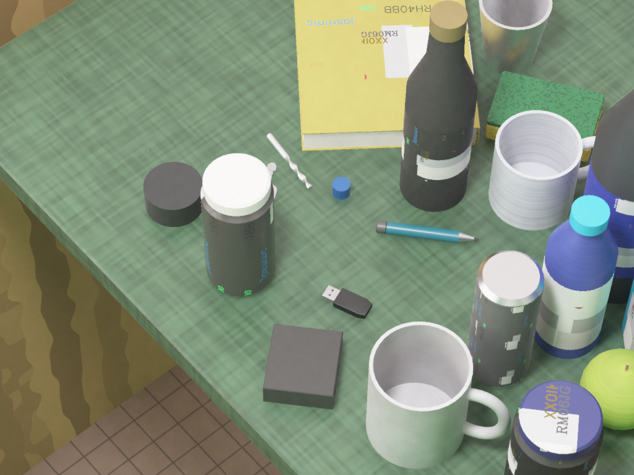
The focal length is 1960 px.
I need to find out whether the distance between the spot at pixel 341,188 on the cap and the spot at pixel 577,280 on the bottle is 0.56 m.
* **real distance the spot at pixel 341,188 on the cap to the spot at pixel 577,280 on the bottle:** 0.27 m
